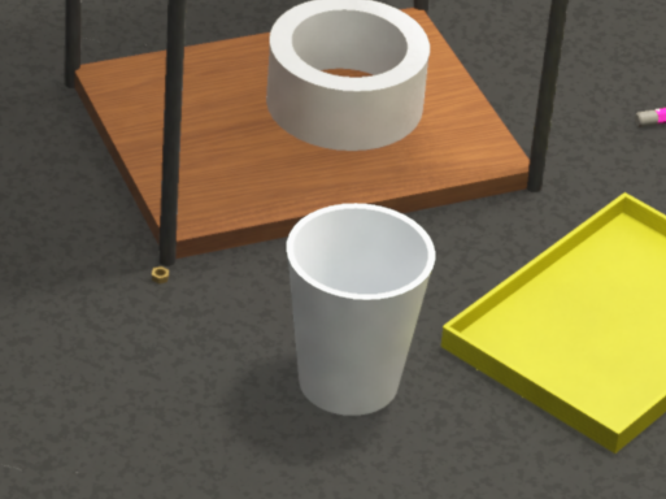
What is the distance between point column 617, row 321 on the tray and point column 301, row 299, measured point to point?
23 cm
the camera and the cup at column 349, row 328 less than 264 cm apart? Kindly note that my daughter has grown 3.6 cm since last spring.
yes
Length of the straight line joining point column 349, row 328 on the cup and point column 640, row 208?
28 cm
